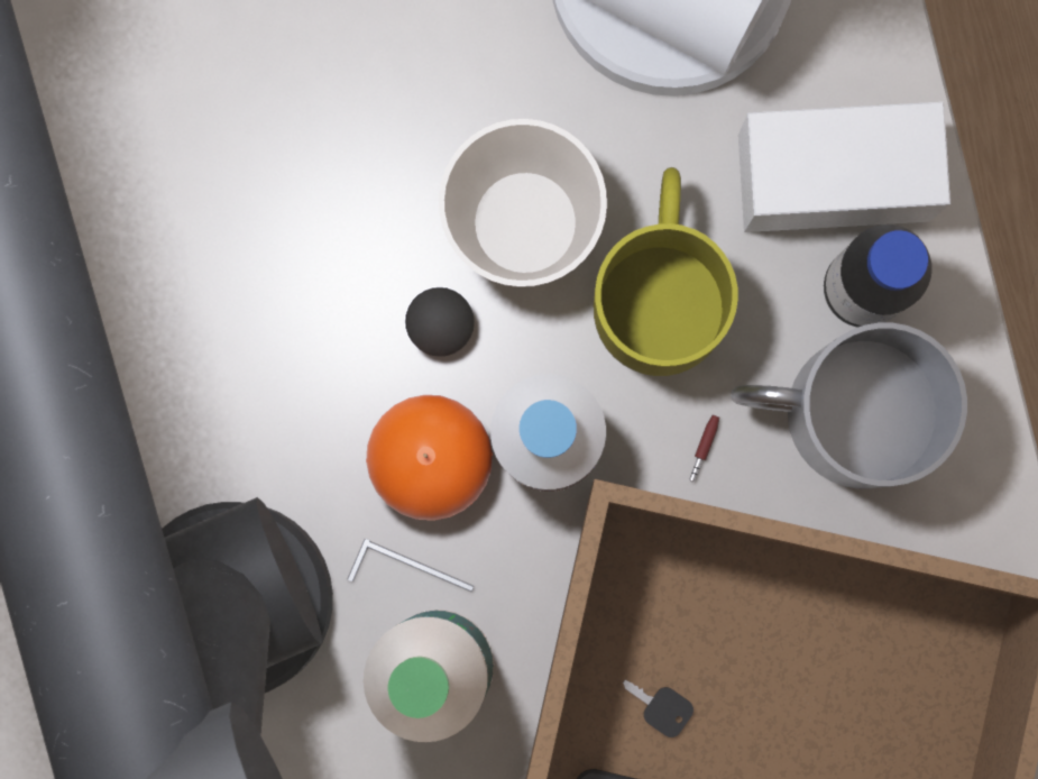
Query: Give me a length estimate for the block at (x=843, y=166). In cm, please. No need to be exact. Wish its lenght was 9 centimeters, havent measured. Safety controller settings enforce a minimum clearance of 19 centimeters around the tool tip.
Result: roughly 11 centimeters
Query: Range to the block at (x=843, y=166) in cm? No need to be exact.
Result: roughly 131 centimeters
